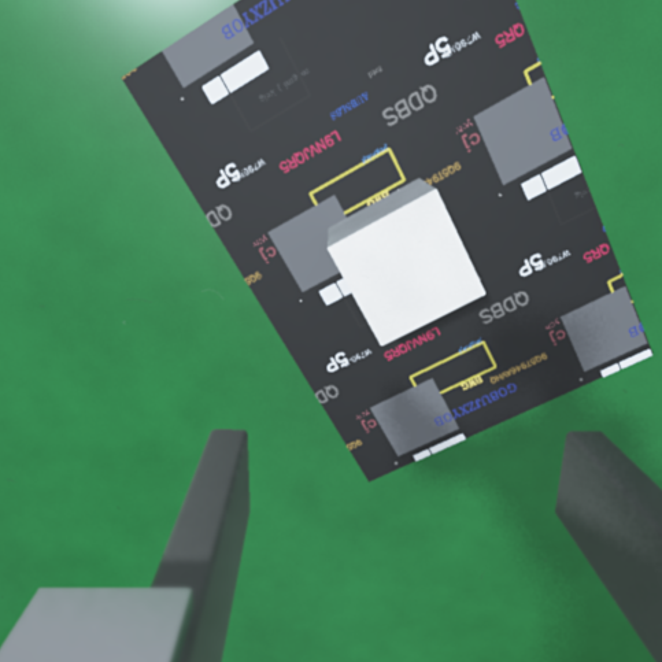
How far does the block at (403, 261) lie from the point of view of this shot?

220 millimetres

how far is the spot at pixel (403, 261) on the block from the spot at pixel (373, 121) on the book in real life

67 millimetres

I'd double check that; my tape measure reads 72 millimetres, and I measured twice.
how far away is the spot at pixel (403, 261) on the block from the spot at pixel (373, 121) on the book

72 millimetres

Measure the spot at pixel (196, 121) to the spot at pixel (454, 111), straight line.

115 millimetres

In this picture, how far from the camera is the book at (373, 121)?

262 millimetres

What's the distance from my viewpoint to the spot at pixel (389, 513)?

352 millimetres

